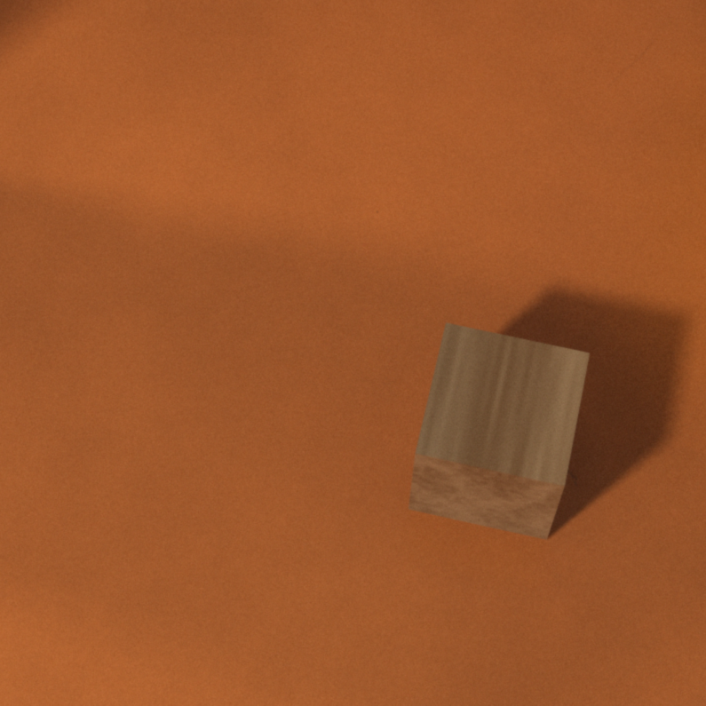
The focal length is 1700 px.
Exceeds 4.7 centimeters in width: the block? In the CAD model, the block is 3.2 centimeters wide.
No.
